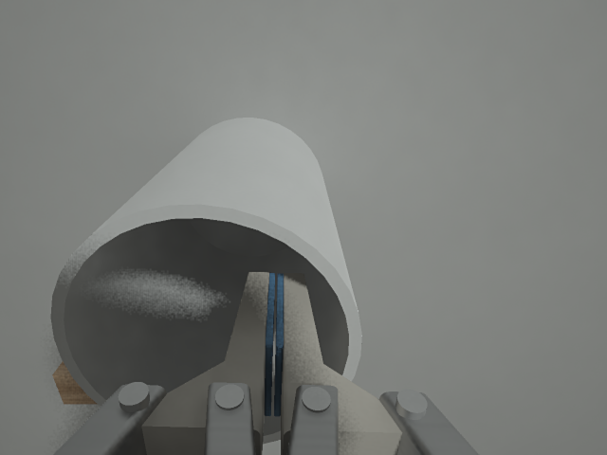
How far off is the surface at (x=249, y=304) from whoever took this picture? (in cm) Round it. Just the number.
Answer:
9
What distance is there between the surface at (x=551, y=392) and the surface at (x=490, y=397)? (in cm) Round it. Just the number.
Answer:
4
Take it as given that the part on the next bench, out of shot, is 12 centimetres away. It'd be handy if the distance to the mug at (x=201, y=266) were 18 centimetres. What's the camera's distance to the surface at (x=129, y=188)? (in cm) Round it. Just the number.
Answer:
19
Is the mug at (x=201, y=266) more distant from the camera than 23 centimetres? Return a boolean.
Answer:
False
